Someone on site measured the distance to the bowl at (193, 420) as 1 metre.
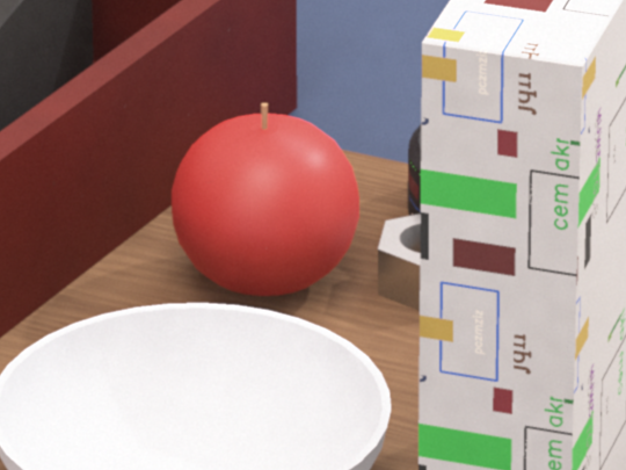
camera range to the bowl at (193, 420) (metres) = 1
